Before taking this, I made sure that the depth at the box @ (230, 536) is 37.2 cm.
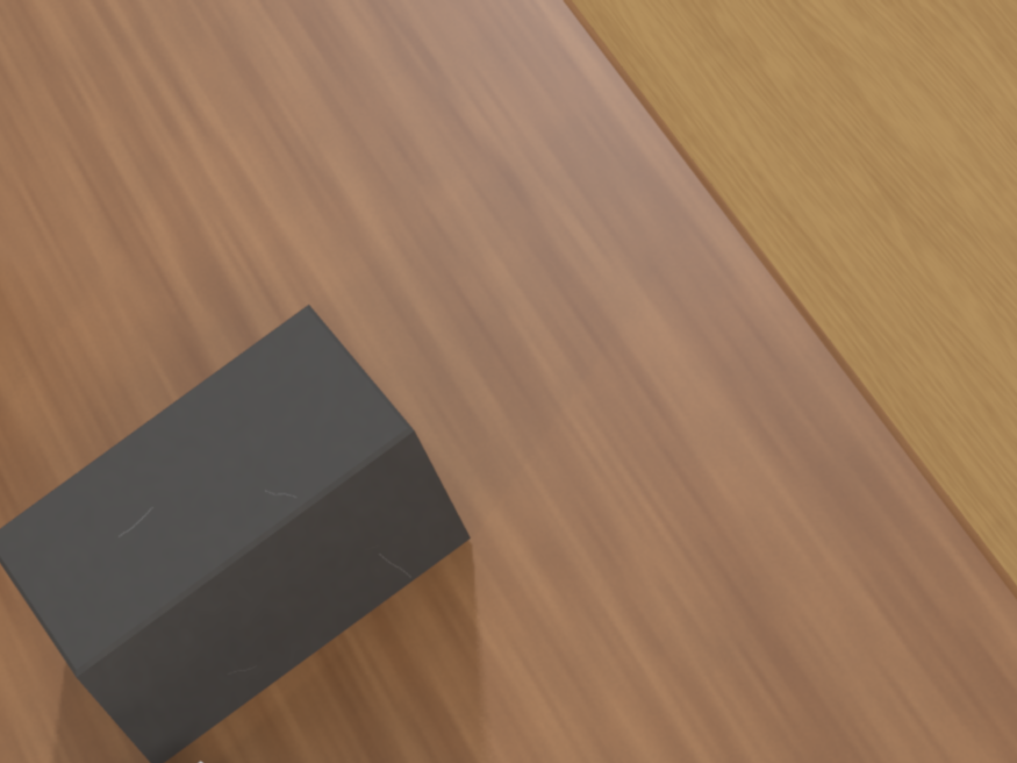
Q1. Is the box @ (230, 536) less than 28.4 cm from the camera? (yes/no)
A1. No

